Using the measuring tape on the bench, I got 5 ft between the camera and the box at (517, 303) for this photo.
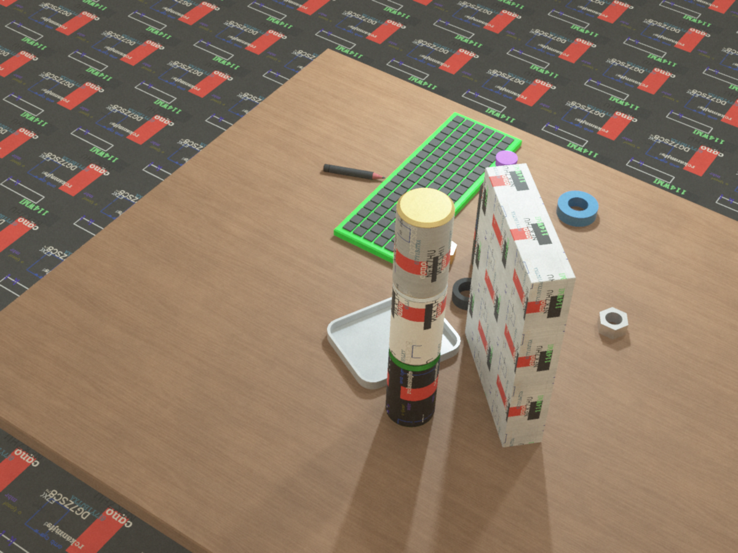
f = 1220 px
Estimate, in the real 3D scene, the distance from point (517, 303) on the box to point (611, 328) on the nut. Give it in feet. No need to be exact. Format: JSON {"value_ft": 1}
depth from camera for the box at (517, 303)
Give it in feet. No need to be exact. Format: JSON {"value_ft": 5}
